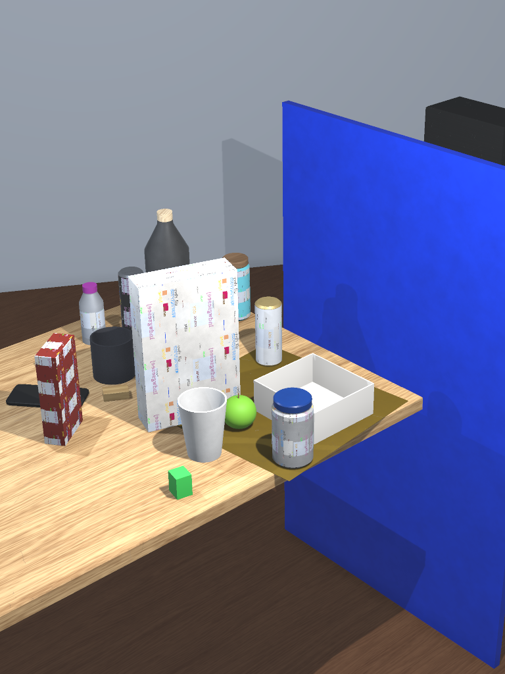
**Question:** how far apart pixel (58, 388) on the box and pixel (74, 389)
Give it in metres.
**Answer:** 0.08 m.

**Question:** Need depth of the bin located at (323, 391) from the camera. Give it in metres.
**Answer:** 2.26 m.

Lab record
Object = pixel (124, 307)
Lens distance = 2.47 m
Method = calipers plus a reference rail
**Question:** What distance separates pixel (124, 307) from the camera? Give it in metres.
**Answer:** 2.47 m.

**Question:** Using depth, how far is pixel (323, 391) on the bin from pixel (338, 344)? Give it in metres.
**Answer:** 0.63 m.

